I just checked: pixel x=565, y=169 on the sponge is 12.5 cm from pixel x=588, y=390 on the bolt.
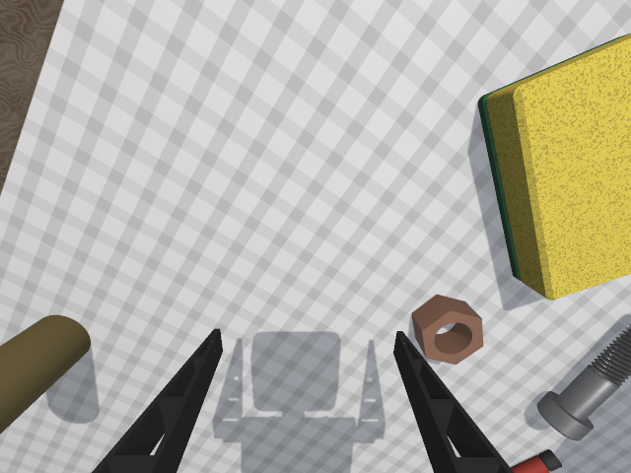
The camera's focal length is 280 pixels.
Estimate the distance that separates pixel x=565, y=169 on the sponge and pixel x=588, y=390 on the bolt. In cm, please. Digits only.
12.5
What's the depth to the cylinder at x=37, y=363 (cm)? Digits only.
11.9
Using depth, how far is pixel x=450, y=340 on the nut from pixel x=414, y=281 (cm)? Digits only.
3.7
